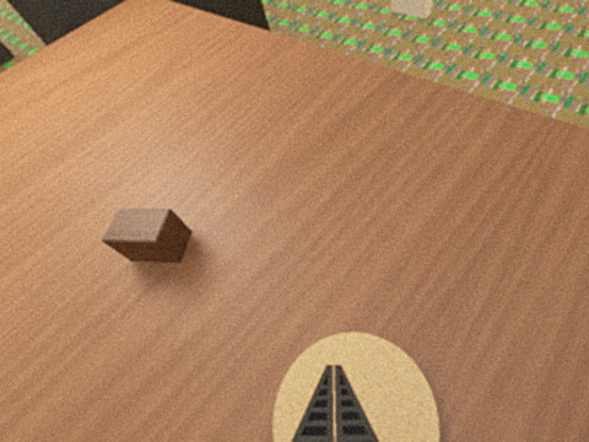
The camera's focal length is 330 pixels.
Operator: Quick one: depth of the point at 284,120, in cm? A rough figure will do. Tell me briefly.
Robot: Roughly 34 centimeters from the viewpoint.
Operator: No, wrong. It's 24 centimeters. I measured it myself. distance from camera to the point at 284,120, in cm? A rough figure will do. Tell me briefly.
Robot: It's 24 centimeters, as stated.
